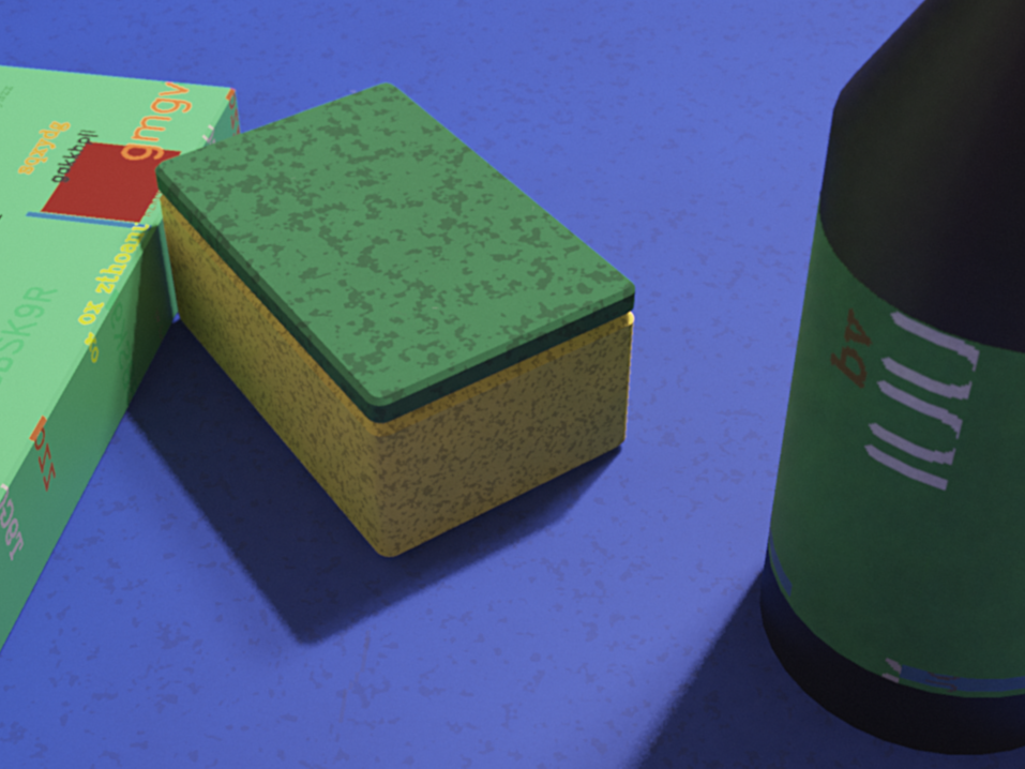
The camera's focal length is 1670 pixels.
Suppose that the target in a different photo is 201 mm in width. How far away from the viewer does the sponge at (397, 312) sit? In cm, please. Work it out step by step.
True size ≈ 6.6 cm
Opposite edges: (260, 413), (523, 192)
Apparent size = √((523 − 260)² + (413 − 192)²) = 344 px
Depth = focal length × true size / apparent size = 1670 × 6.6 / 344 = 32.0 cm
